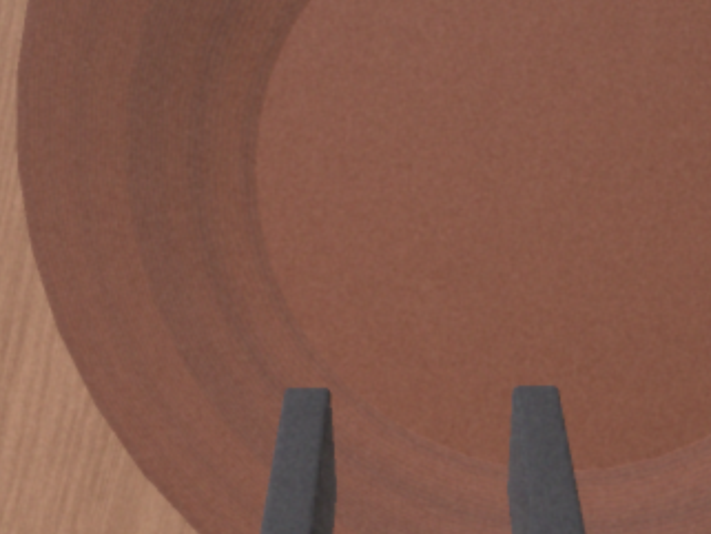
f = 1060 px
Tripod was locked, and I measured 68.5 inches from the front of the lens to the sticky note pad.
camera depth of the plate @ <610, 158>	8.8 inches
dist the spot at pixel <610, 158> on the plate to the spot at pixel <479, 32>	1.5 inches
